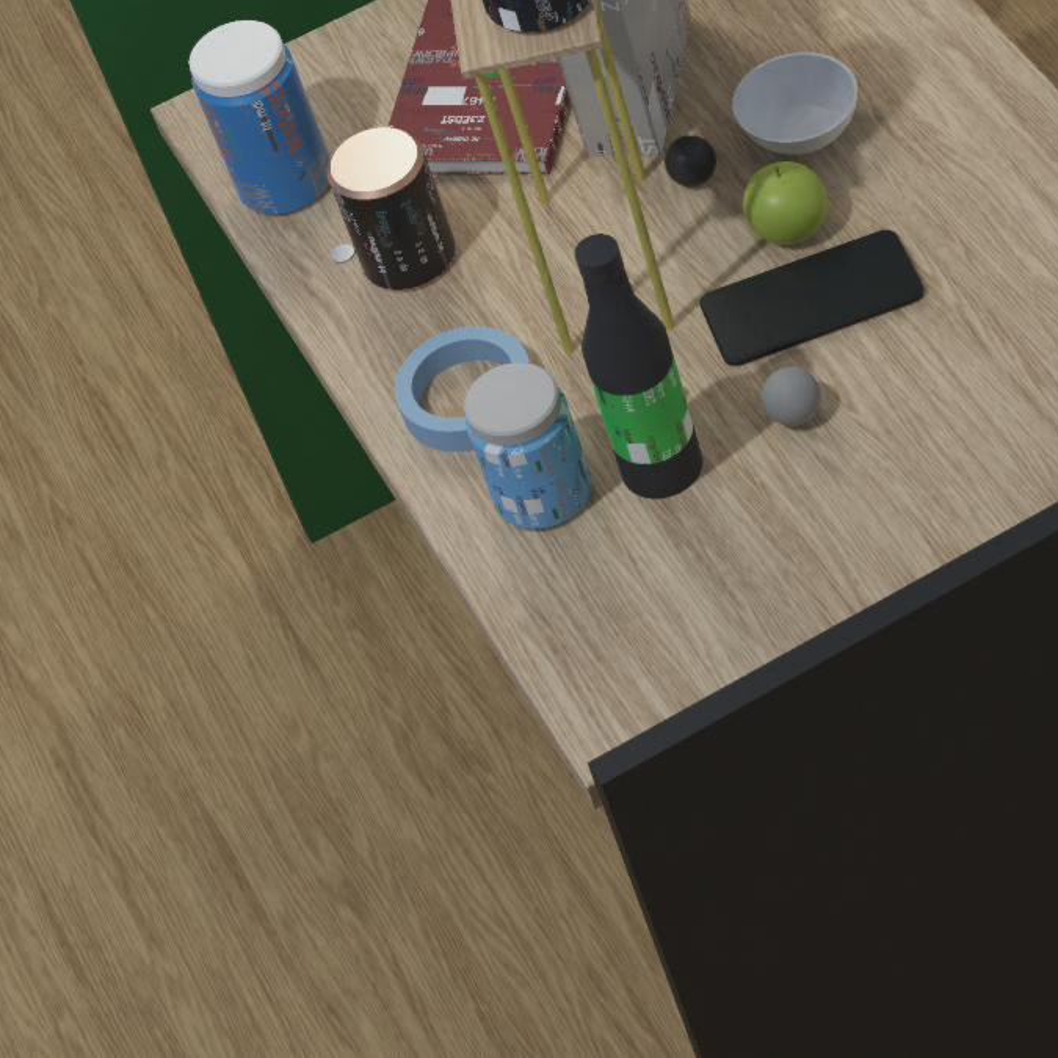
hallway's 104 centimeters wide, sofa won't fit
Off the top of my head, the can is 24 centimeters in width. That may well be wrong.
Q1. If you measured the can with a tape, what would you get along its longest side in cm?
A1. It measures roughly 13 centimeters.

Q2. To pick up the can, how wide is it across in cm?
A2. It's about 7 centimeters across.

